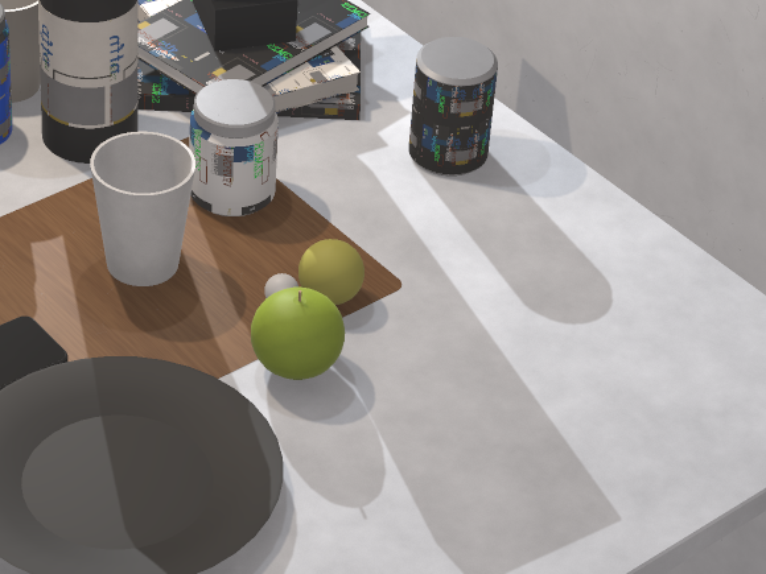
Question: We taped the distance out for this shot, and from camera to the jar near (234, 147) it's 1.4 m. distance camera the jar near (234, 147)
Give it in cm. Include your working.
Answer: Distance from the camera ≈ 140.0 cm (from the question)
Answer: 140.0 cm
